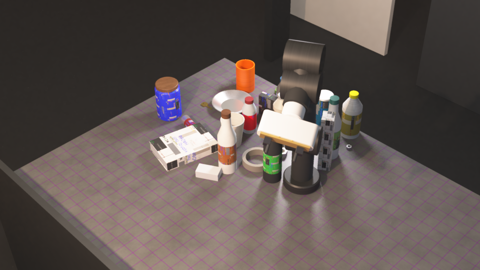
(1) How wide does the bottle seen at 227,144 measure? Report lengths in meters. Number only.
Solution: 0.06
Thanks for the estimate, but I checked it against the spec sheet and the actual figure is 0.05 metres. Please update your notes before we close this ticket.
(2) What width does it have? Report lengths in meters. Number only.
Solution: 0.05
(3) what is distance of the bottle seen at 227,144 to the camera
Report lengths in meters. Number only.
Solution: 1.77
